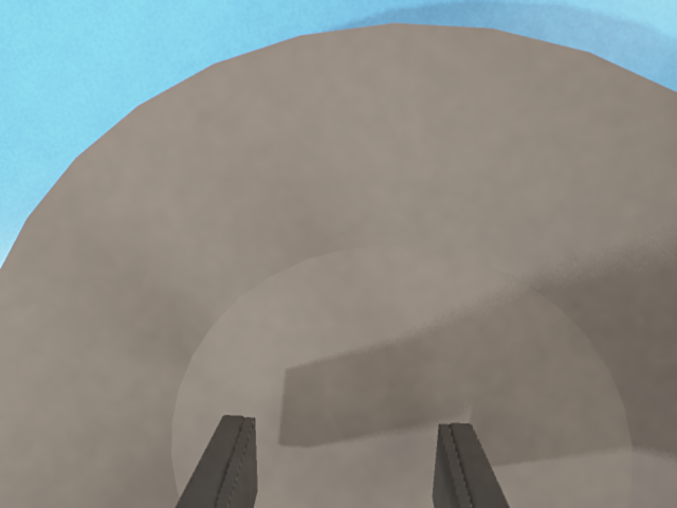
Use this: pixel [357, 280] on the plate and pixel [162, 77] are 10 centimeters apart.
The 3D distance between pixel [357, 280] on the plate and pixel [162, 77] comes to 10 centimeters.
